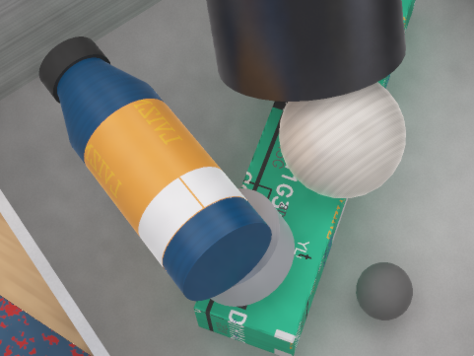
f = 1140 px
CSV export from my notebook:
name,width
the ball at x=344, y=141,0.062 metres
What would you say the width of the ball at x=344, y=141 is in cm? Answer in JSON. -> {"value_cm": 6.2}
